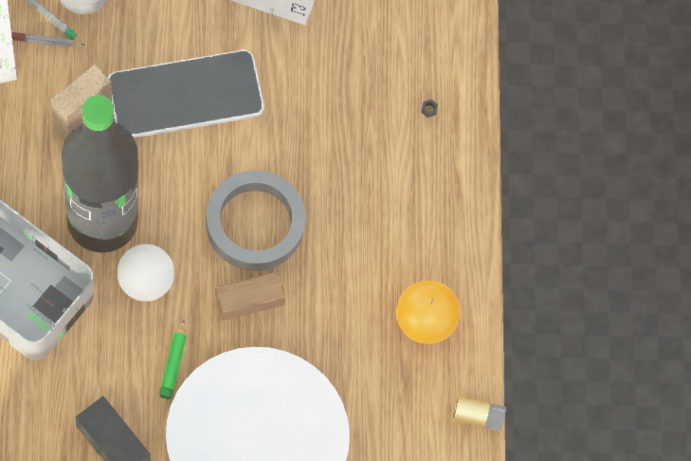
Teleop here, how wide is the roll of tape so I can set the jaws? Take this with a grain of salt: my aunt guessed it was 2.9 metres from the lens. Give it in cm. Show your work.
Distance from the camera ~ 258.7 cm
Opposite edges: (207, 216), (304, 225)
Span in the image = sqrt((304 - 207)**2 + (225 - 216)**2) = 97 px
Focal length ~ 2460 px
Physical span = distance from the camera * span in the image / focal length = 258.7 * 97 / 2460 = 10.2 cm
